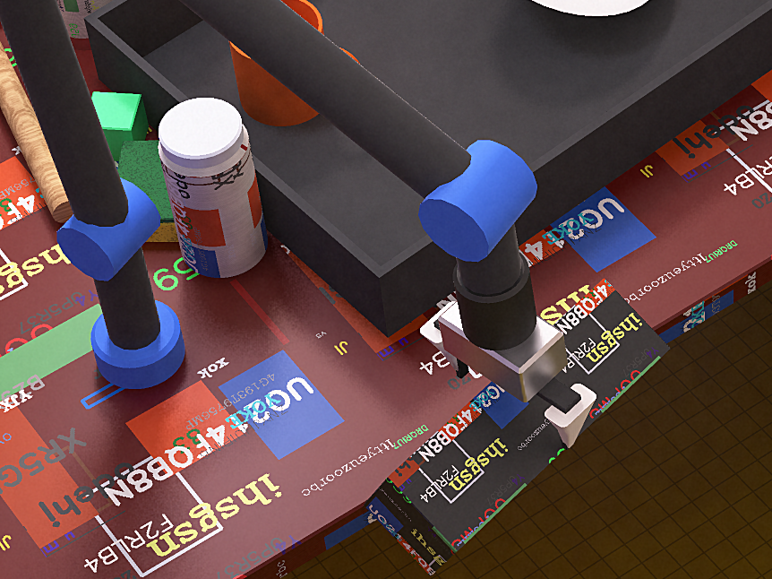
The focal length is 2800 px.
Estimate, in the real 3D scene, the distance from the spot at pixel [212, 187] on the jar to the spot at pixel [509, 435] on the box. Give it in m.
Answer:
~0.39 m
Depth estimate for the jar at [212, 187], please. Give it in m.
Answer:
The jar at [212, 187] sits about 2.2 m away.
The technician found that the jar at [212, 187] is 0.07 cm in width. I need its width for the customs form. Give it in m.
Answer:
It looks closer to 0.07 m, so I'd double-check that 0.07 cm.
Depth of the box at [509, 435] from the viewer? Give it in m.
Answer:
1.95 m, roughly.
